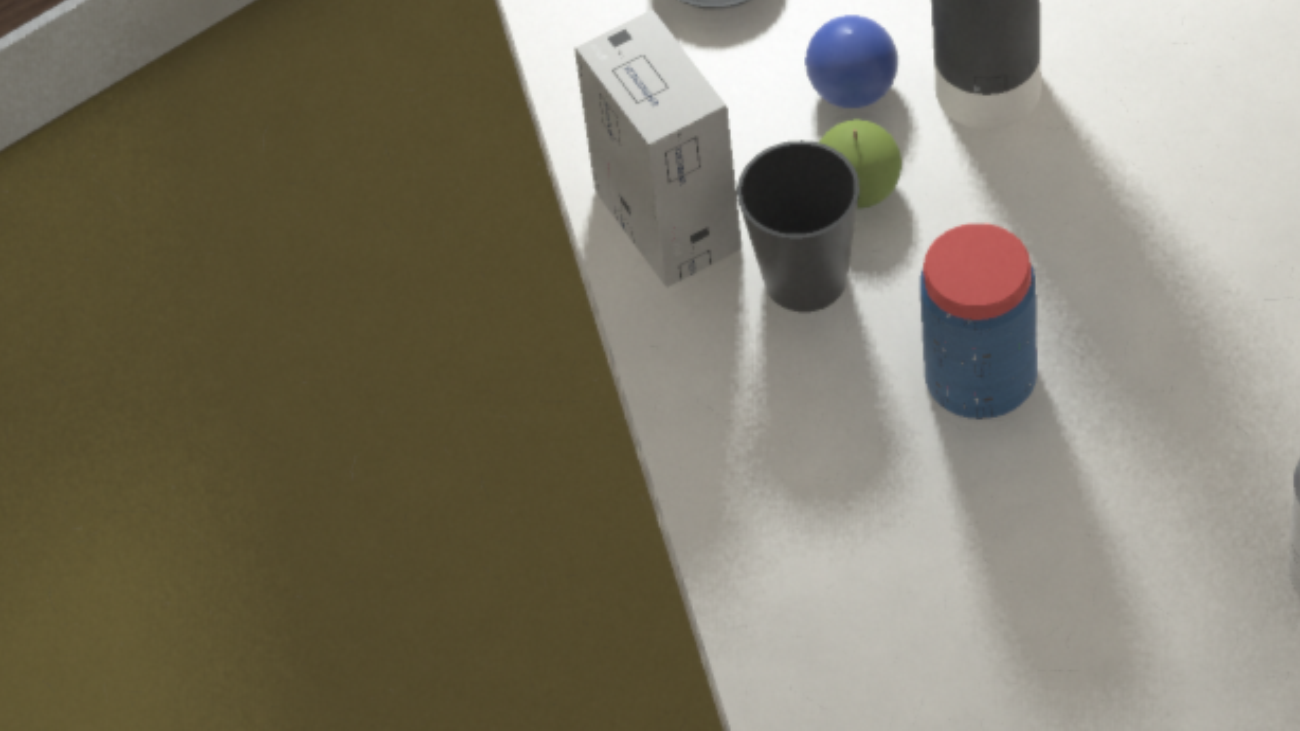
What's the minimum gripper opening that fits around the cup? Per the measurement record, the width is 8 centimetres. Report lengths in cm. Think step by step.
Physical size ≈ 8.0 cm (as stated)
No estimate is needed, so the answer is 8.0 cm.
